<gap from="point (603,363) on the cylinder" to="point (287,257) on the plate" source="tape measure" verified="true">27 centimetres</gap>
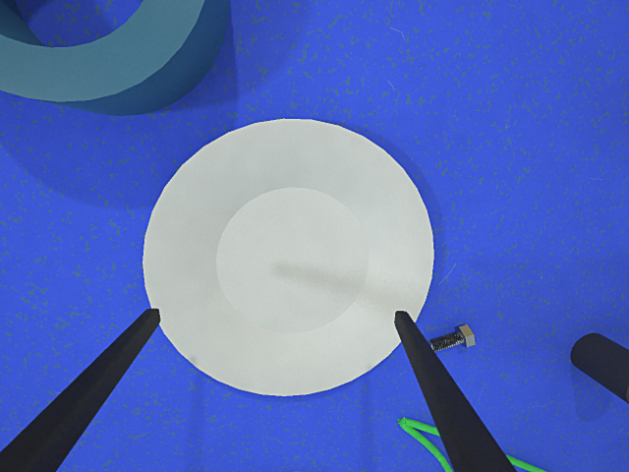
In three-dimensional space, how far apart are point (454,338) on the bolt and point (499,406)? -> Roughly 10 centimetres.
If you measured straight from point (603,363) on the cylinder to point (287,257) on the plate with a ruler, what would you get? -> 27 centimetres.
